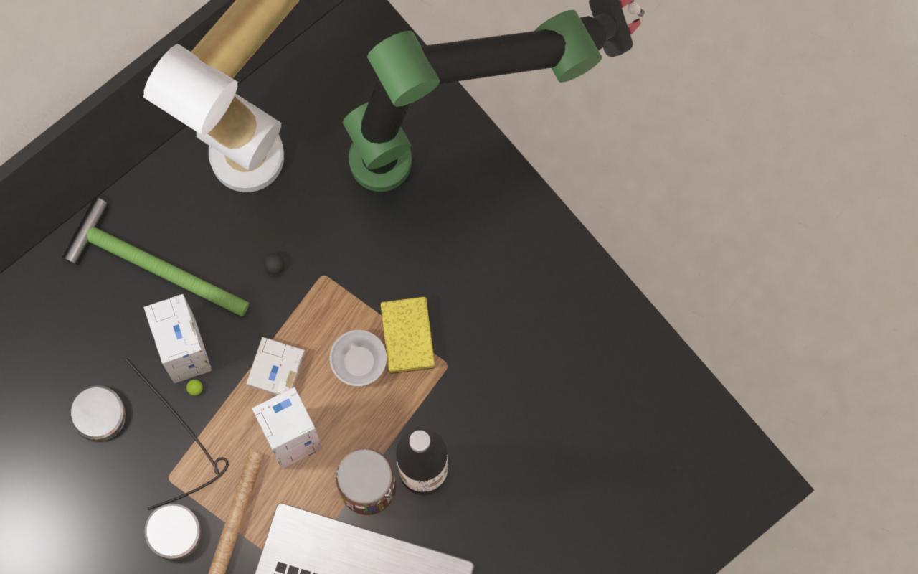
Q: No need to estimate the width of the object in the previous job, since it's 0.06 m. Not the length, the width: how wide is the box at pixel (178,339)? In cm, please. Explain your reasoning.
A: Depth ≈ 423.1 cm
Edge pixels: (156, 346), (198, 332)
Size in pixels = √((198 − 156)² + (346 − 332)²) = 44 px
Focal length ≈ 2790 px
Actual size = depth × size in pixels / focal length = 423.1 × 44 / 2790 = 6.7 cm
